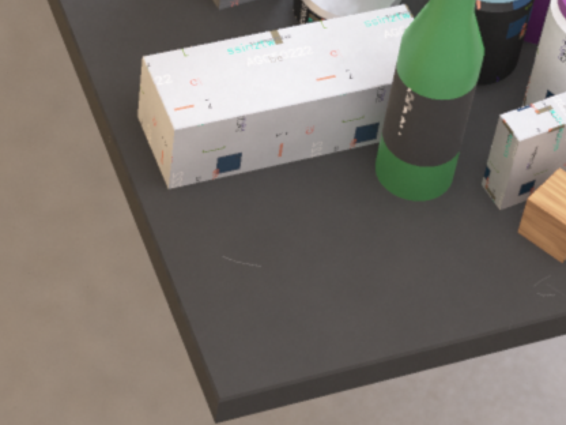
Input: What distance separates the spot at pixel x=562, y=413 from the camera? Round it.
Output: approx. 2.3 metres
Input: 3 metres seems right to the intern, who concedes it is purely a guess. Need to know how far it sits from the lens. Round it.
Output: approx. 2.3 metres
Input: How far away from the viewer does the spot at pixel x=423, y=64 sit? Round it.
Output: approx. 1.6 metres
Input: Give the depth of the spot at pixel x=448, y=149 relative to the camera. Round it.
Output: approx. 1.6 metres
